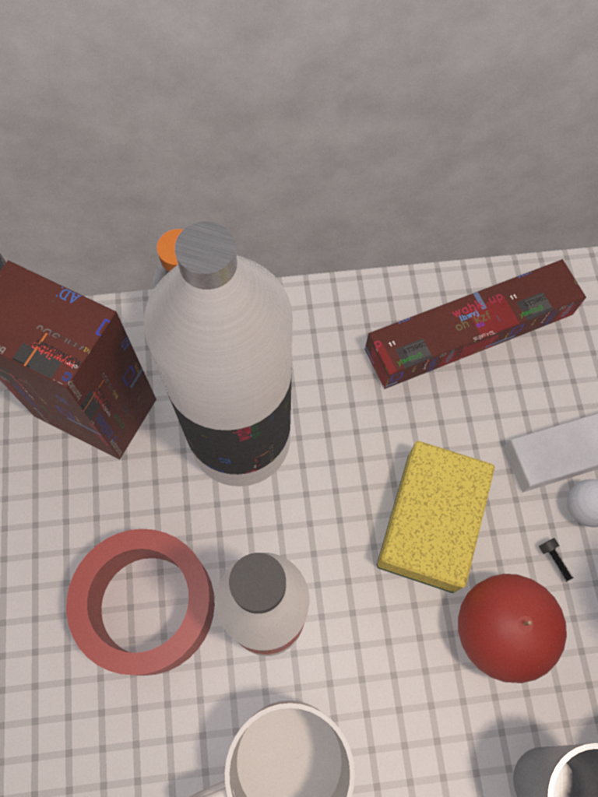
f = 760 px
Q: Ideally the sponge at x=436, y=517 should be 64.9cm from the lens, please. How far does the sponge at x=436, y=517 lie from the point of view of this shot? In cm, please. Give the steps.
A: Actual size ~ 6.9 cm
Opposite edges: (394, 505), (479, 529)
Size in the image = sqrt((479 - 394)**2 + (529 - 505)**2) = 88 px
Distance = focal length * actual size / size in the image = 760 * 6.9 / 88 = 59.6 cm
